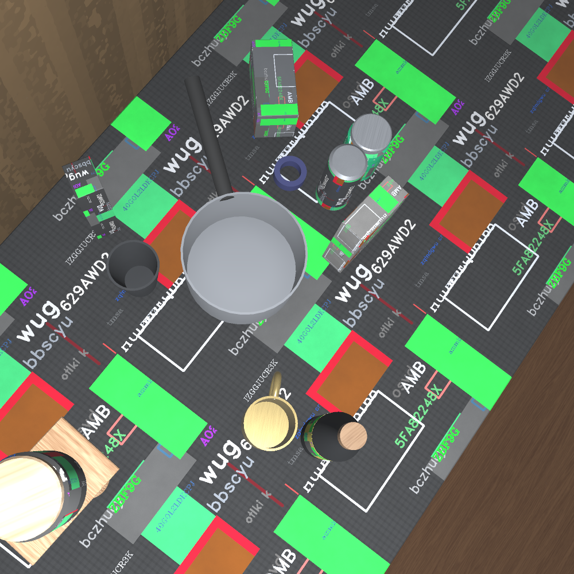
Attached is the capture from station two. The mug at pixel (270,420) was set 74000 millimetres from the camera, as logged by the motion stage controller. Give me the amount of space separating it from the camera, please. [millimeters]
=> That 74000 millimetres doesn't fit this picture. I'd estimate 989 millimetres.
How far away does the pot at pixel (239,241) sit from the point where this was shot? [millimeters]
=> Around 1039 millimetres
